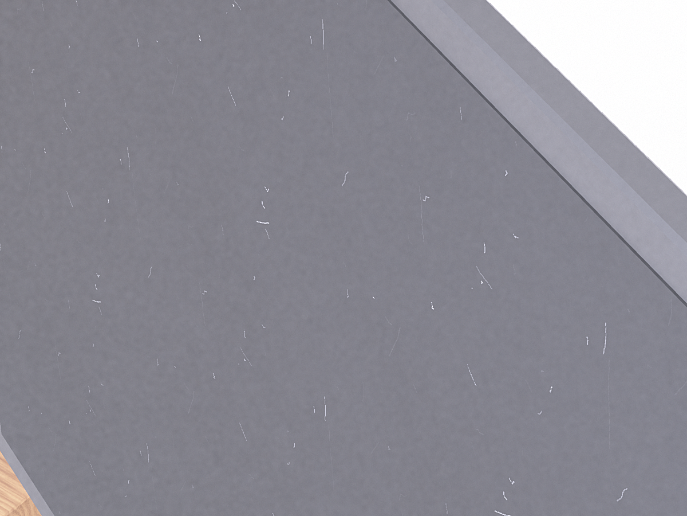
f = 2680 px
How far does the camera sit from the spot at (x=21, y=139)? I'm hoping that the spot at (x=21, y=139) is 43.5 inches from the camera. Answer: 26.3 inches or so.
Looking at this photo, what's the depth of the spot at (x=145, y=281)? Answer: 24.2 inches.
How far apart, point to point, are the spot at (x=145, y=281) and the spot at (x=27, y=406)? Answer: Looks like 5.7 inches.
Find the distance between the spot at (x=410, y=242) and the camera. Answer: 18.5 inches from the camera.
